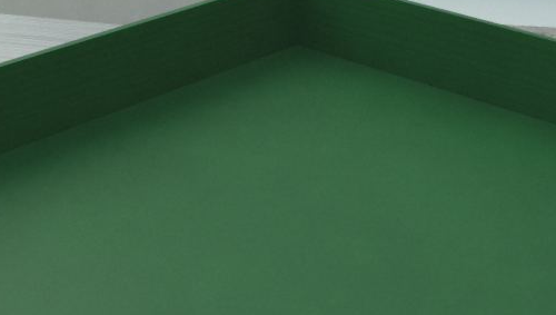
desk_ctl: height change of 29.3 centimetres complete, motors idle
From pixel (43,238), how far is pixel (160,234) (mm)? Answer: Straight line: 27 mm.
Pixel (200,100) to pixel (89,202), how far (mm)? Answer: Estimated: 73 mm.
